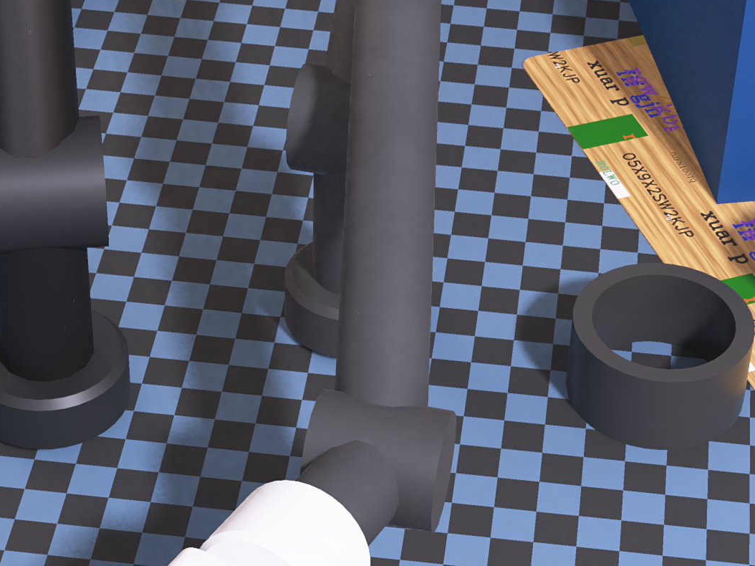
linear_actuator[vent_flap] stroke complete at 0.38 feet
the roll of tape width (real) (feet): 0.3
